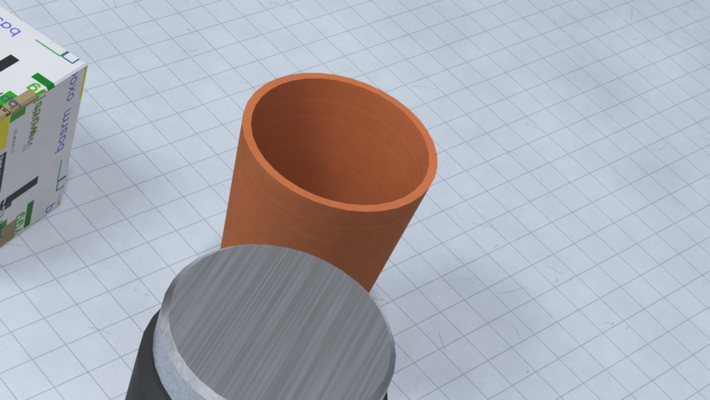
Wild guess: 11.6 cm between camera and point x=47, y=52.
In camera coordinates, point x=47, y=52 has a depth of 56.1 cm.
